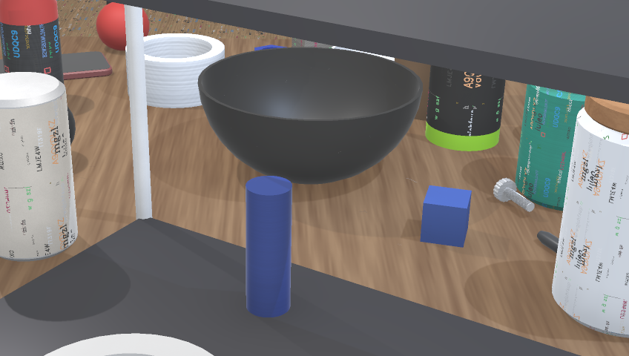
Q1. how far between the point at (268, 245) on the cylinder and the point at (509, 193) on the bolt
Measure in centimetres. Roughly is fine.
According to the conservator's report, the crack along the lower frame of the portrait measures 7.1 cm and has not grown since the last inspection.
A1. Approx. 27 cm.

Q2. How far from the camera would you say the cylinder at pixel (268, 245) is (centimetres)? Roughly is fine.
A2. Approx. 61 cm.

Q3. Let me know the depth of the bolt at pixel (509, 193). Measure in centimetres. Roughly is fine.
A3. Approx. 79 cm.

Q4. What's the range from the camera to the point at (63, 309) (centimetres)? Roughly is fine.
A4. Approx. 63 cm.

